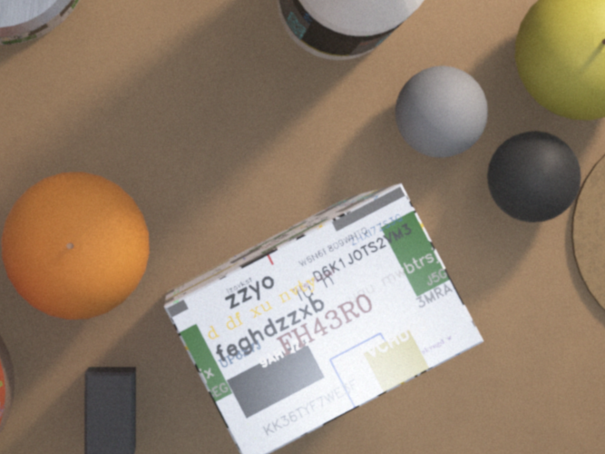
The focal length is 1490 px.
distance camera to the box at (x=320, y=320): 55 centimeters.
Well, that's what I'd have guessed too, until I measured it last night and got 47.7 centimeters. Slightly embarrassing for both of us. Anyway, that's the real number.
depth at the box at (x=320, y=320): 47.7 centimeters.
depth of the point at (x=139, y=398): 62.1 centimeters.
